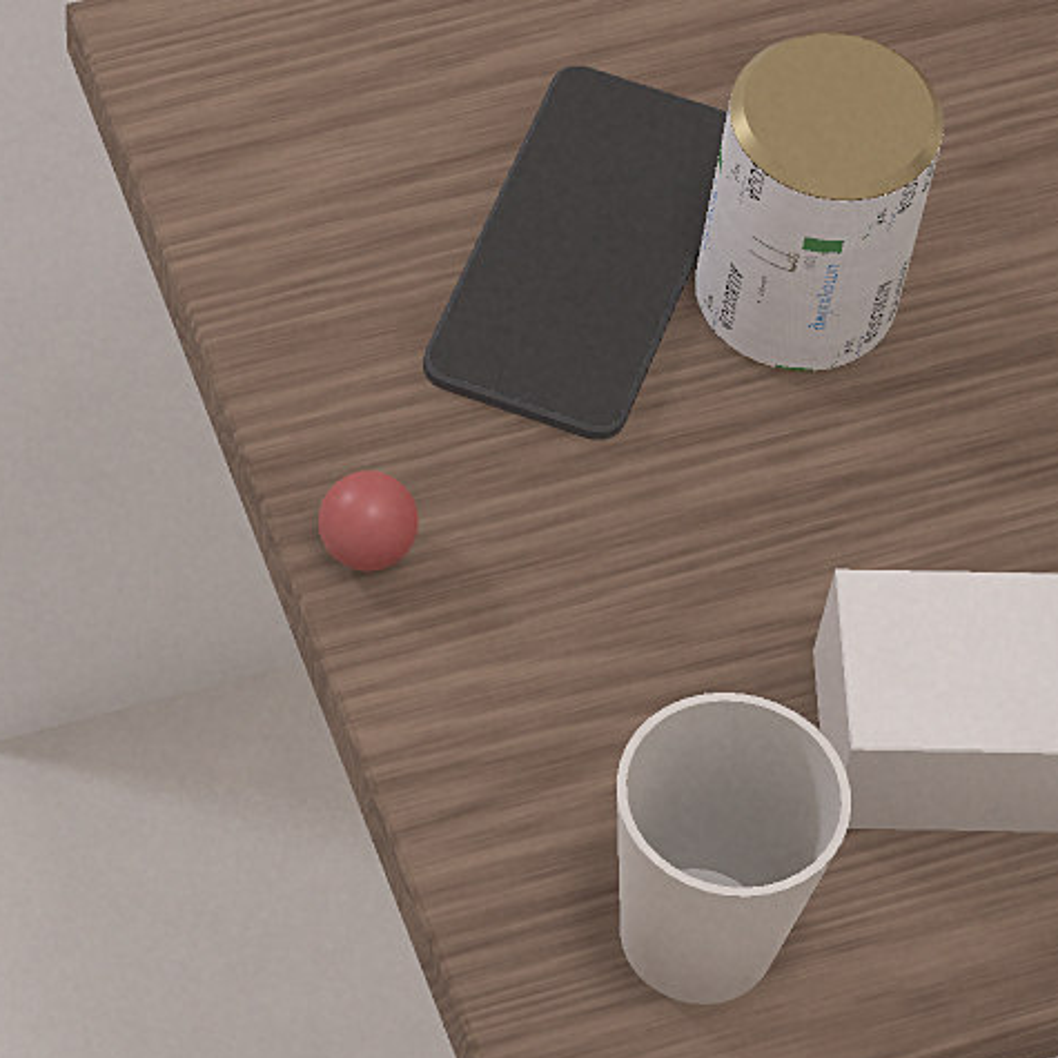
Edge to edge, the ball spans 0.03 meters.
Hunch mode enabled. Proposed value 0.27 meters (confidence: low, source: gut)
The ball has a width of 0.03 meters.
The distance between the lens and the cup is 1.42 meters.
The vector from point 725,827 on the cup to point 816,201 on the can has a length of 0.22 meters.
